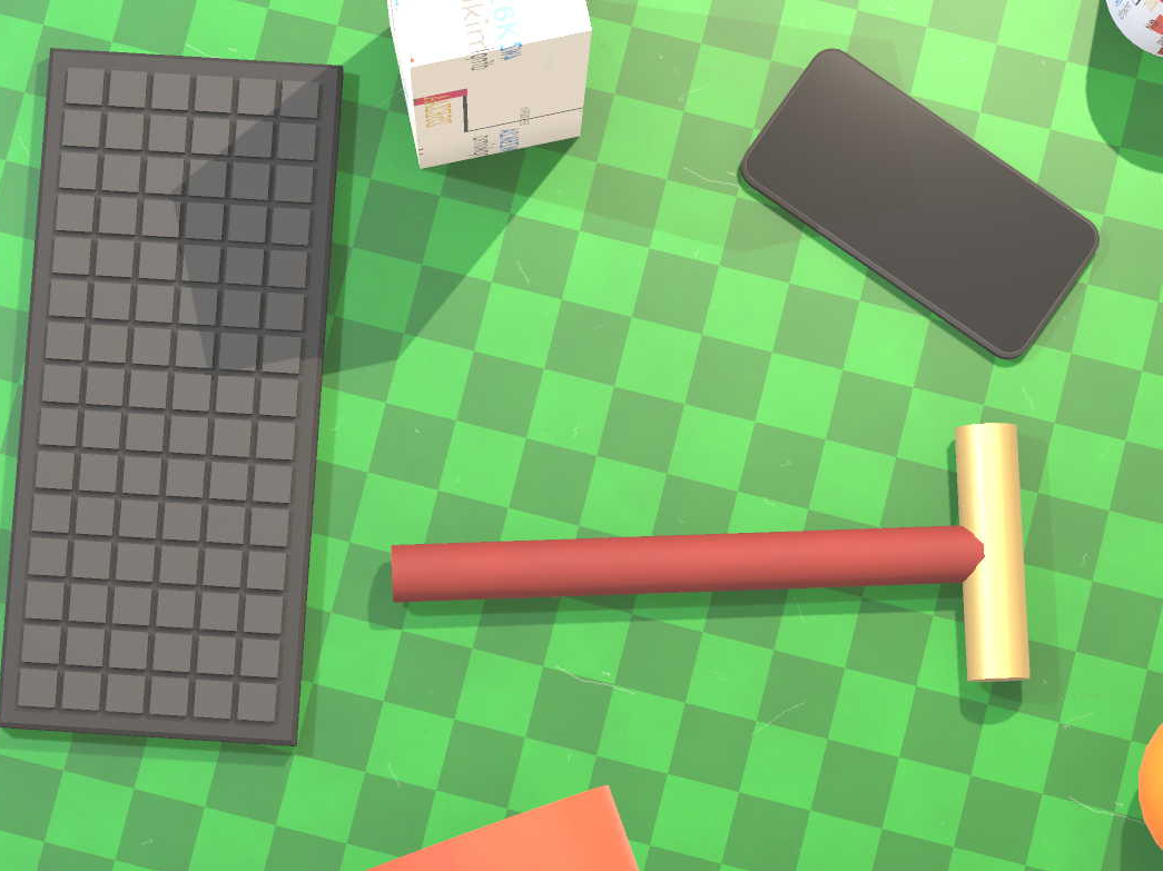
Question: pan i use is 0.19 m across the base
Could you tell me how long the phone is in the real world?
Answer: roughly 0.15 m

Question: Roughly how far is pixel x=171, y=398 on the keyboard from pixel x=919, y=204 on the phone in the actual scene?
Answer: roughly 0.34 m

